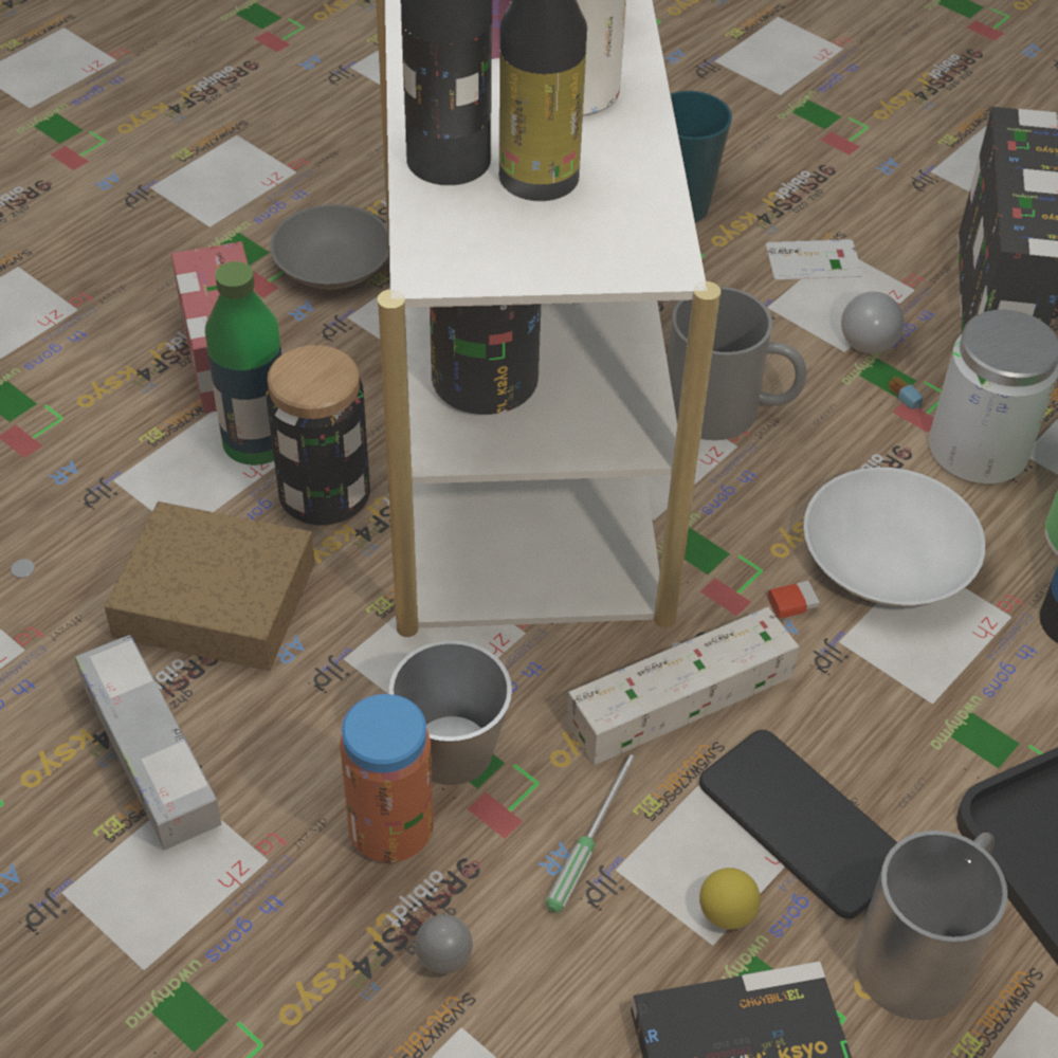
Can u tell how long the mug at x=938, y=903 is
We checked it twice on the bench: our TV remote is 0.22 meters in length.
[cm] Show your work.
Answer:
Distance from the camera ≈ 119.9 cm
Endpoints: (900, 1016), (961, 836)
Apparent size = √((961 - 900)² + (1016 - 836)²) = 190 px
Focal length ≈ 1790 px
True size = distance from the camera × apparent size / focal length = 119.9 × 190 / 1790 = 12.7 cm
